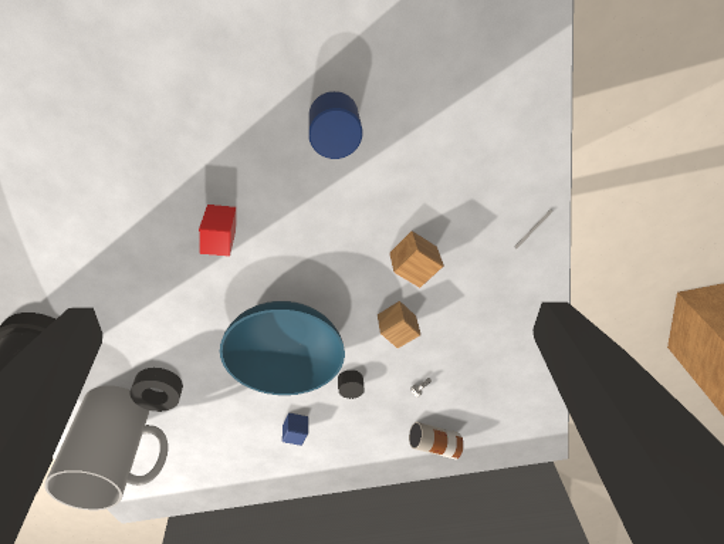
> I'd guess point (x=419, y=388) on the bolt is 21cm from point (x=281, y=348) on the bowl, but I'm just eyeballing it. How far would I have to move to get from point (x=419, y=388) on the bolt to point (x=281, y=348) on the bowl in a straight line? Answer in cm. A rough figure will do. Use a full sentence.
From point (x=419, y=388) on the bolt to point (x=281, y=348) on the bowl it is 18cm.
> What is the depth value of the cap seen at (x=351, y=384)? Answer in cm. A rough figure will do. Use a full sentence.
The camera is separated from the cap seen at (x=351, y=384) by 57cm.
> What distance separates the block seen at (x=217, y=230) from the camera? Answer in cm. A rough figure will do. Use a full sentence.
Seen from the camera, the block seen at (x=217, y=230) lies at a depth of 40cm.
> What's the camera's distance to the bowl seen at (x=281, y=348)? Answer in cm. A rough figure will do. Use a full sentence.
The distance between the lens and the bowl seen at (x=281, y=348) is 55cm.
